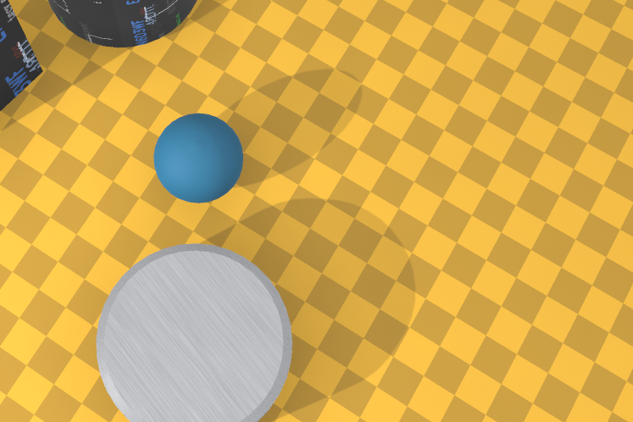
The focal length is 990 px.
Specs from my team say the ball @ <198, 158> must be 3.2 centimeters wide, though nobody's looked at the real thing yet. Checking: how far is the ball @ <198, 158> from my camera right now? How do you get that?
Actual size ≈ 4.1 cm
Edges: (153, 158), (242, 158)
Apparent size = 242 - 153 = 89 px
Depth = focal length · actual size / apparent size = 990 · 4.1 / 89 = 45.6 cm
